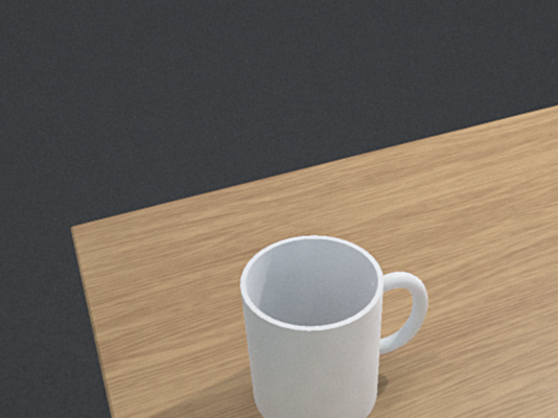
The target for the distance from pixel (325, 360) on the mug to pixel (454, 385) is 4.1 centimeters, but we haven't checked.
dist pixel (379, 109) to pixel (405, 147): 198.1 centimeters
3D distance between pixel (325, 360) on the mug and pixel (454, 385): 12.2 centimeters
